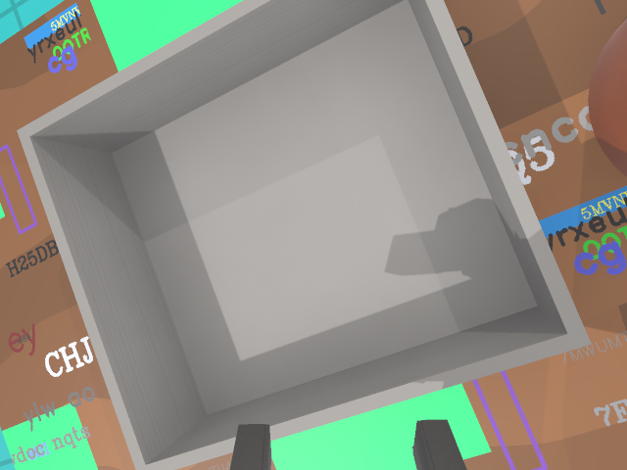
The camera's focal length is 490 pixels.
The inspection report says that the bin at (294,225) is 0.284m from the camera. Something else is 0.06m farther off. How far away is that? It works out to 0.344m.
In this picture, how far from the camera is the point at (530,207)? That's 0.191m.
